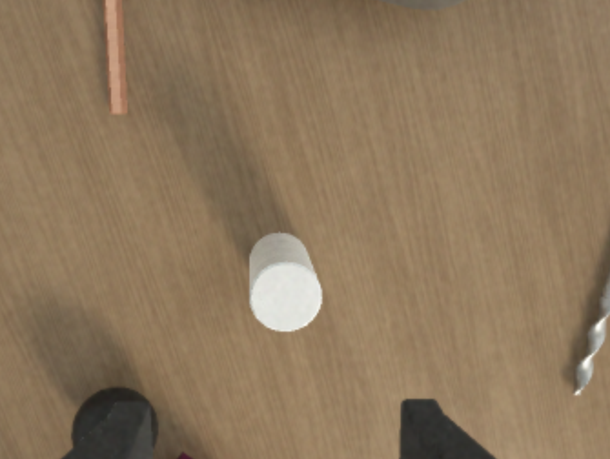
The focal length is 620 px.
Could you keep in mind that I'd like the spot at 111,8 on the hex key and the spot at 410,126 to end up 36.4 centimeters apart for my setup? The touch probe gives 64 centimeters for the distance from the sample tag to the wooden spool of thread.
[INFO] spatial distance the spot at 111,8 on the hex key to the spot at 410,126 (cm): 14.1
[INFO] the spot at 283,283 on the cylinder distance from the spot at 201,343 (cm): 8.2
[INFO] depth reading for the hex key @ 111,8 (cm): 25.7
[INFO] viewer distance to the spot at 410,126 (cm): 28.5
